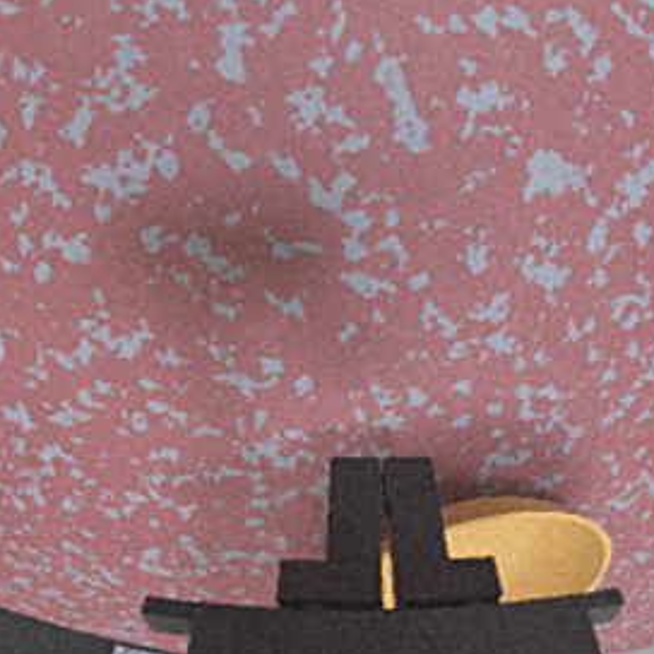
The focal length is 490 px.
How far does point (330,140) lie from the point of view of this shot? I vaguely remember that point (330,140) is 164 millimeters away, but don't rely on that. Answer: 128 millimeters
